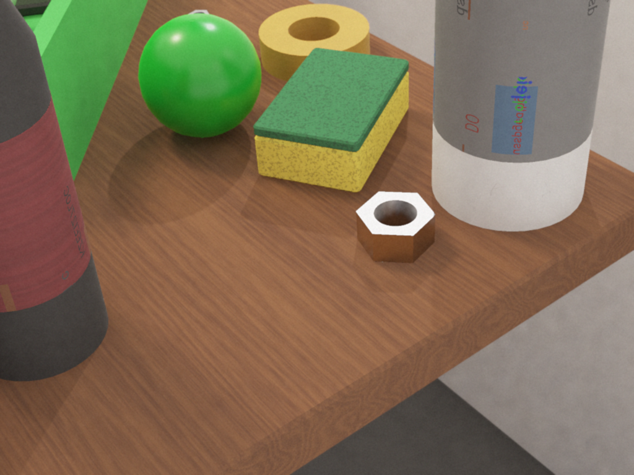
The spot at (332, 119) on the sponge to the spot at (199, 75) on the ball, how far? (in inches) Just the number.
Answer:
2.8
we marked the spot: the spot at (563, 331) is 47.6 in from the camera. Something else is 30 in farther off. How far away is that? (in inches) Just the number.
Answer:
77.6
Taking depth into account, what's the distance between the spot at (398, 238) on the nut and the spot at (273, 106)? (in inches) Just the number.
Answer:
4.4
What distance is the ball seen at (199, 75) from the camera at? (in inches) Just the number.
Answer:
20.1
